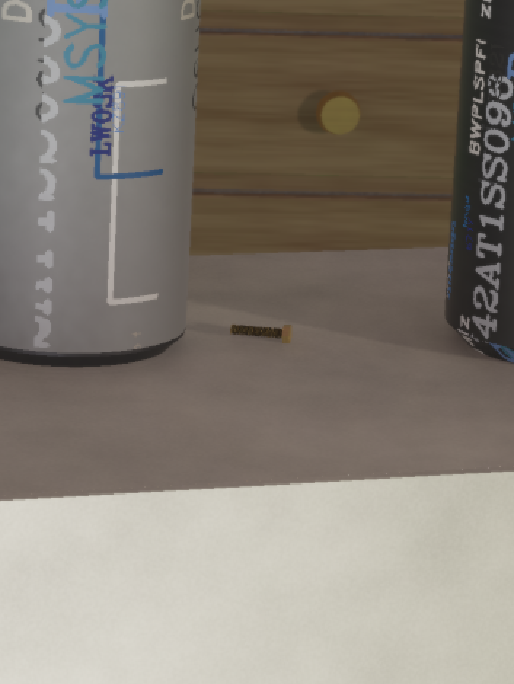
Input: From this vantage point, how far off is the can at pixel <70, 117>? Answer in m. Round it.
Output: 0.84
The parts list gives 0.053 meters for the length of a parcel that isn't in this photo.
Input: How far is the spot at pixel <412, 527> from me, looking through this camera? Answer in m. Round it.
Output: 0.79
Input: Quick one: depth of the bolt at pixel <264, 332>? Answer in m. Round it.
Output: 0.9
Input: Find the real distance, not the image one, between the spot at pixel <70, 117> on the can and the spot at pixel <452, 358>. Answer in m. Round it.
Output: 0.13
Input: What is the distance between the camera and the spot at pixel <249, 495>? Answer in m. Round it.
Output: 0.77
